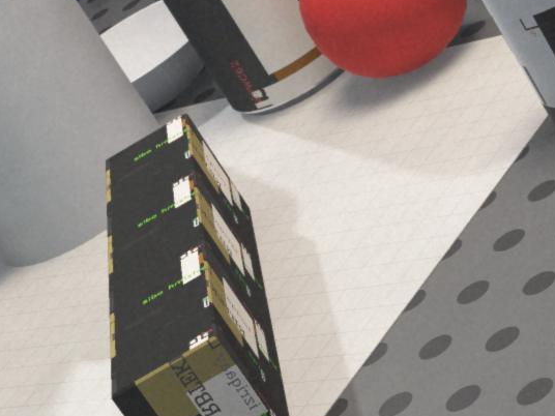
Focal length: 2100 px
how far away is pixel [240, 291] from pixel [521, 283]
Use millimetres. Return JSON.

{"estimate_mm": 98}

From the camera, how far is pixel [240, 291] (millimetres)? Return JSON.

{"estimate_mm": 678}

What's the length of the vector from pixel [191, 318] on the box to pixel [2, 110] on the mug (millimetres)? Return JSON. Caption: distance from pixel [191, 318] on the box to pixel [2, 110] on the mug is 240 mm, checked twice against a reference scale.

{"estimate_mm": 240}

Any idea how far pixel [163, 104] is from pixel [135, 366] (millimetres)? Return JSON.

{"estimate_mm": 344}

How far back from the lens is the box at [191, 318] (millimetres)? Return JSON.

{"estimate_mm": 613}

